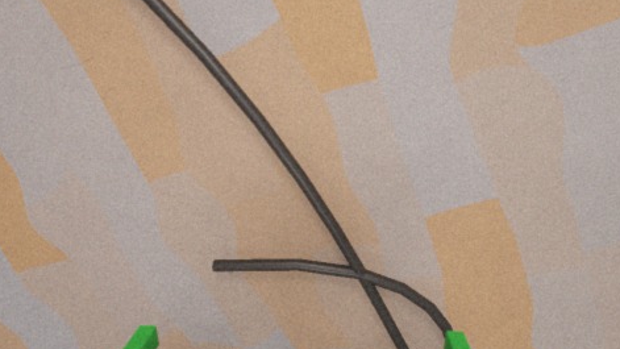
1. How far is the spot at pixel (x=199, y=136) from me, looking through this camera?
about 178 mm
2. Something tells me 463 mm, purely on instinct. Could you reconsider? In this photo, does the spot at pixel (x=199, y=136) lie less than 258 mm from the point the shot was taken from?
yes
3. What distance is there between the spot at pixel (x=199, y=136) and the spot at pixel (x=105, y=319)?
about 138 mm
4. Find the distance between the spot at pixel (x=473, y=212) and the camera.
about 176 mm
